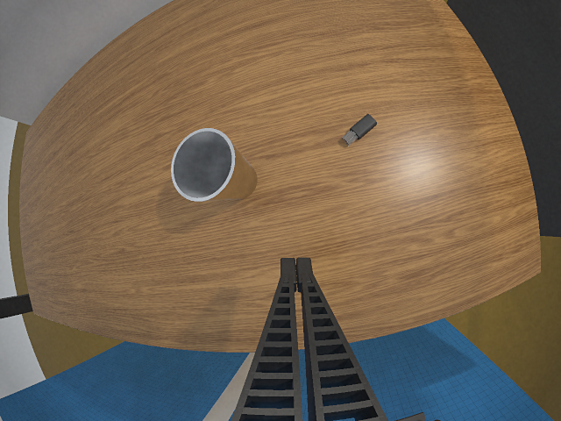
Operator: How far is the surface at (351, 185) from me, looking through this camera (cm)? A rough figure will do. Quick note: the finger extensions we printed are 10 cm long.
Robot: 26 cm
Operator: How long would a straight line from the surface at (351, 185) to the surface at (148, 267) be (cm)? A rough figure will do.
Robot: 31 cm
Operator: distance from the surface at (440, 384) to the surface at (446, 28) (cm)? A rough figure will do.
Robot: 69 cm
